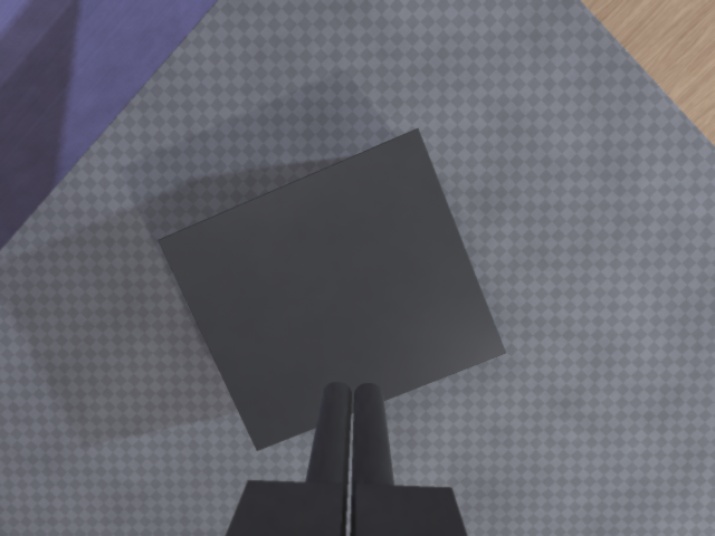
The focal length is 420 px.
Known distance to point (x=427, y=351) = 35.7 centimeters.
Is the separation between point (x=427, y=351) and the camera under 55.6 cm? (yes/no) yes
